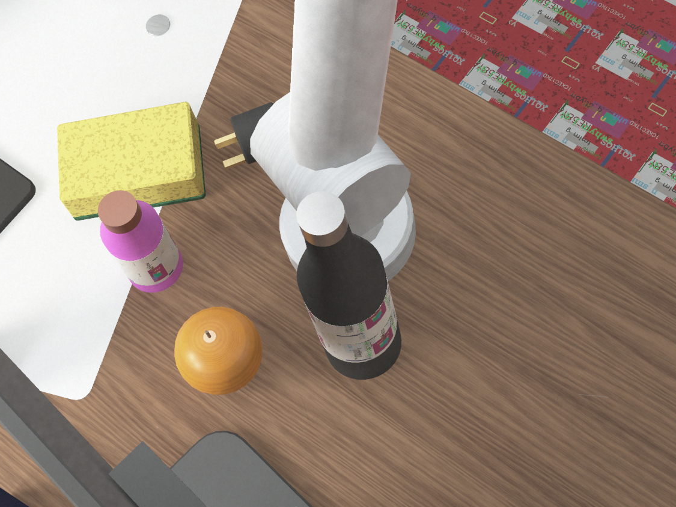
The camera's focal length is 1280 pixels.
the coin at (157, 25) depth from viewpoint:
114.3 cm
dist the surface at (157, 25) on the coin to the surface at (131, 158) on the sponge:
16 cm
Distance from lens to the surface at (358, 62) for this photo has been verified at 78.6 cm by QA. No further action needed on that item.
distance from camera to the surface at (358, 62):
78.6 cm
